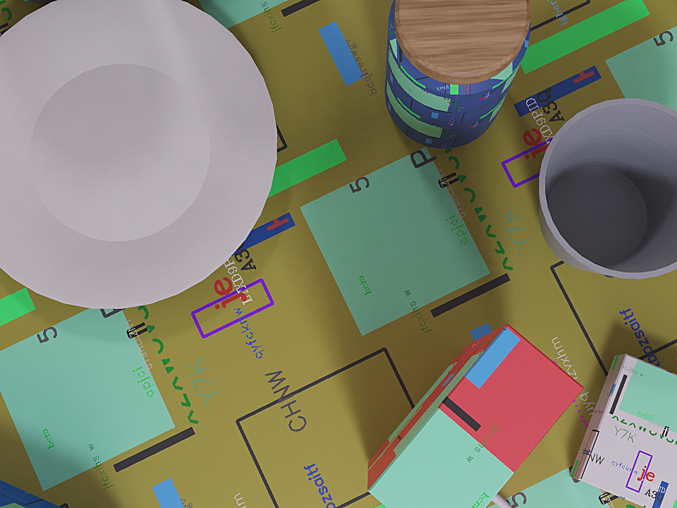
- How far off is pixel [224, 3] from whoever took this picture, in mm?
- Approximately 617 millimetres
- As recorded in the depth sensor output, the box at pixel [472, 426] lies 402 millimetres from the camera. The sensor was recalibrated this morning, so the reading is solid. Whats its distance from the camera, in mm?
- 402 millimetres
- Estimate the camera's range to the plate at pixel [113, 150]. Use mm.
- Approximately 602 millimetres
